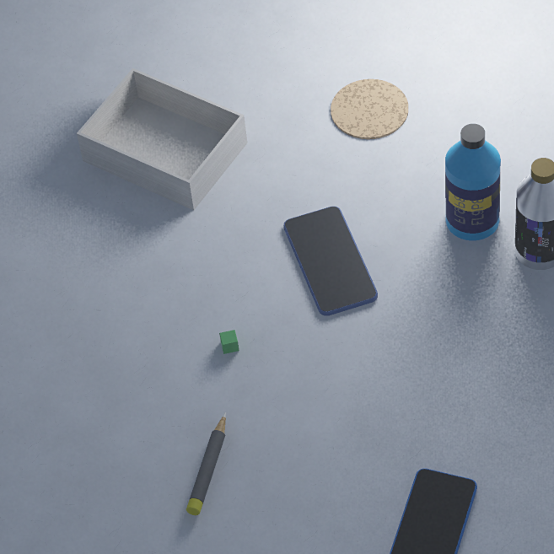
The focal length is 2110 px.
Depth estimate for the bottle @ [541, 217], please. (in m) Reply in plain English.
It's about 2.54 m away.
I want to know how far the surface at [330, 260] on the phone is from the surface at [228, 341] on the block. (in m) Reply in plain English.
Around 0.18 m.
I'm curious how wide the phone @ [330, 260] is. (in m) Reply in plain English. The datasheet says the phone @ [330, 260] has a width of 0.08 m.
0.08 m
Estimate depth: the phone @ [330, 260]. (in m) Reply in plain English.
The camera is 2.78 m from the phone @ [330, 260].
